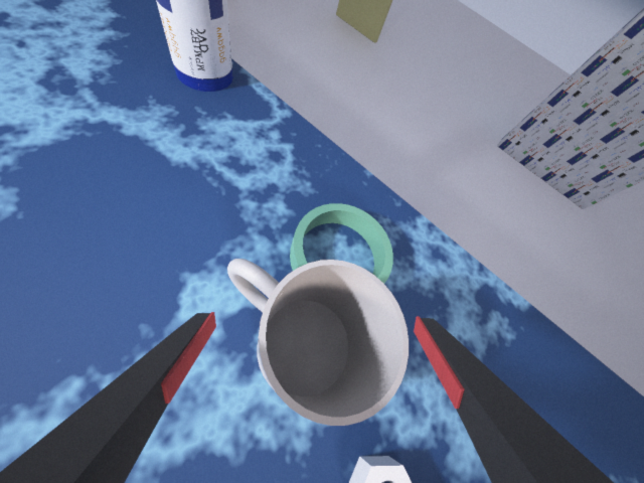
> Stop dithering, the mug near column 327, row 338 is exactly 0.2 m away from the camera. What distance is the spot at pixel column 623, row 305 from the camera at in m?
1.48
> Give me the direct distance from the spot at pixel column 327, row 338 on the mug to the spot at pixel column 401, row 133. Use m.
1.785
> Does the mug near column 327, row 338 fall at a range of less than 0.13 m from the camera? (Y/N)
N
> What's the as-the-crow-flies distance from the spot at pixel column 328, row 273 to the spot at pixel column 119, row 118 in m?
0.268
